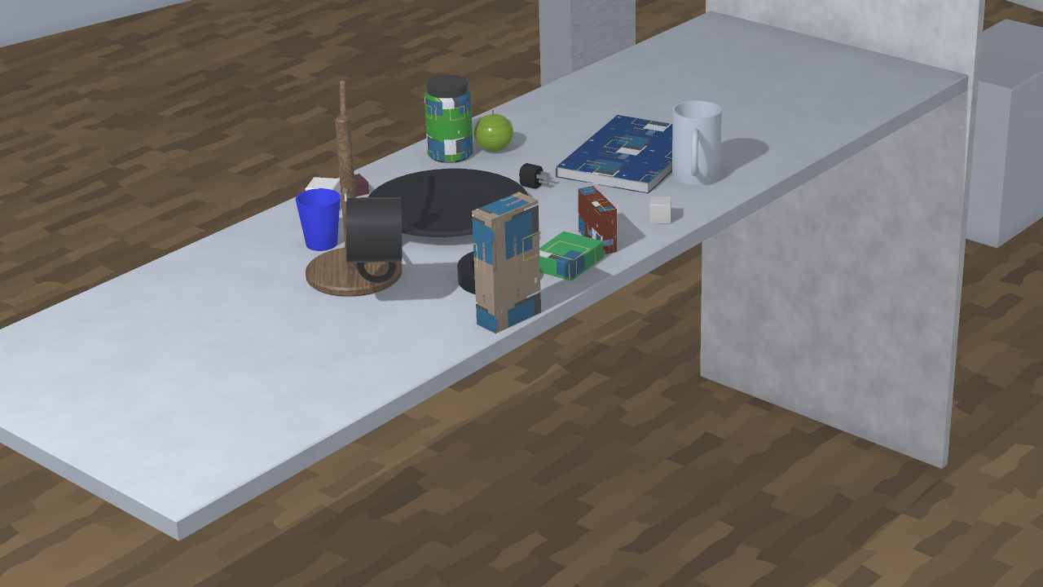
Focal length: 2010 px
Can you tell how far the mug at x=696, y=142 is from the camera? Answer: I'd say 10.2 feet.
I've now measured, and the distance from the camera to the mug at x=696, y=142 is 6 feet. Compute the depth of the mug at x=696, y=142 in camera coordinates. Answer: It's 6 feet.
